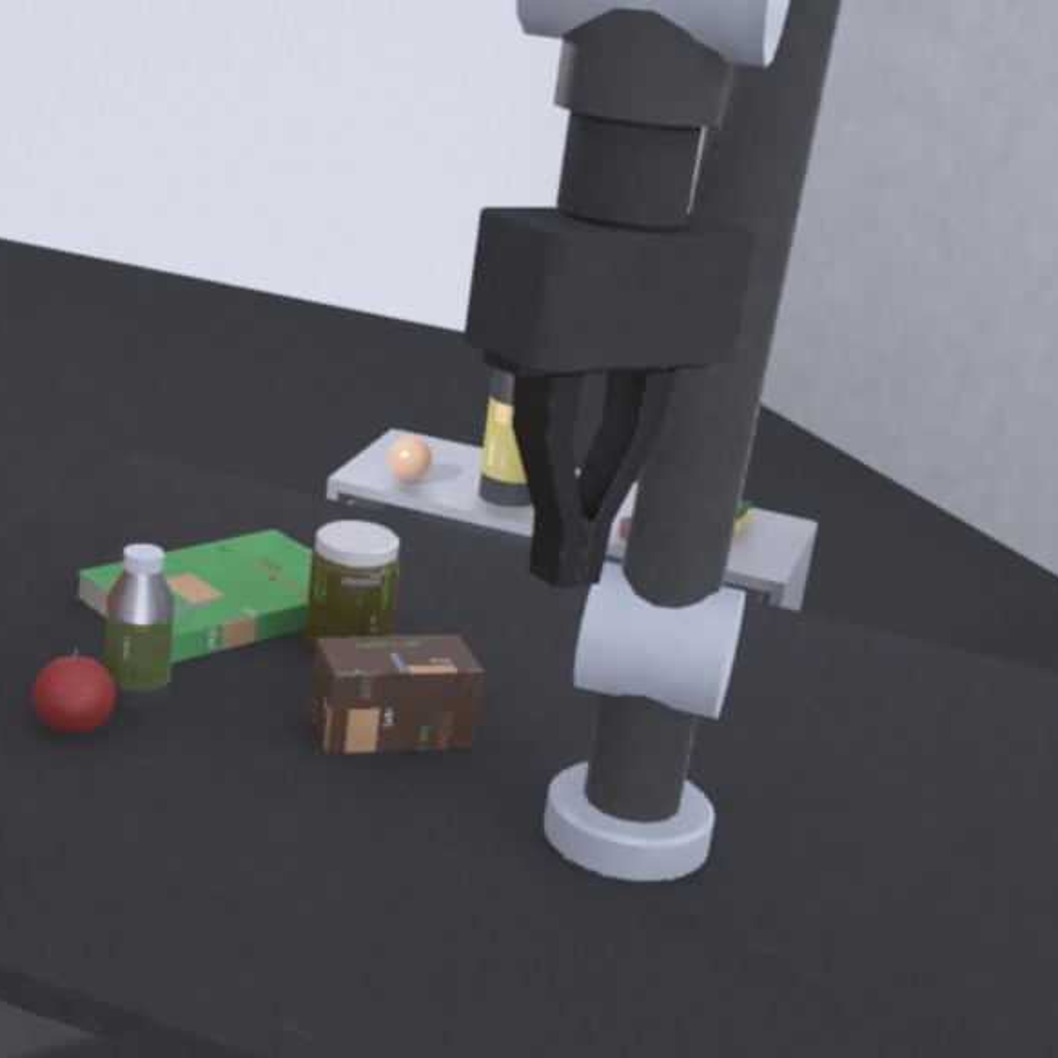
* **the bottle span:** 0.13 m
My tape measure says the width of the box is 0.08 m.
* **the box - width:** 0.08 m
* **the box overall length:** 0.12 m
